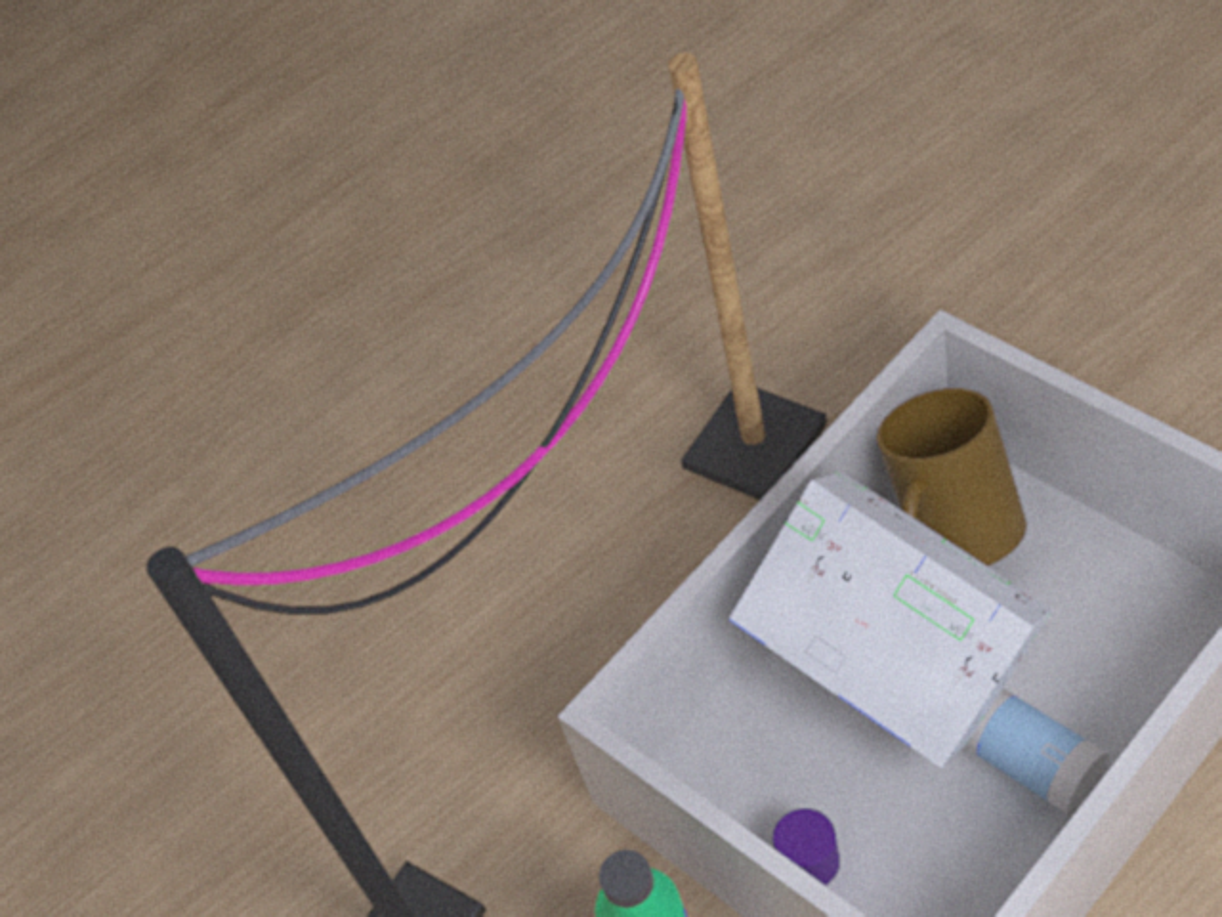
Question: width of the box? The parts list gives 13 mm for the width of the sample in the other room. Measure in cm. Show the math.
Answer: Distance from the camera ≈ 114.9 cm
Opposite edges: (774, 543), (999, 690)
Apparent size = √((999 - 774)² + (690 - 543)²) = 269 px
Focal length ≈ 1860 px
Physical size = distance from the camera · apparent size / focal length = 114.9 · 269 / 1860 = 16.6 cm
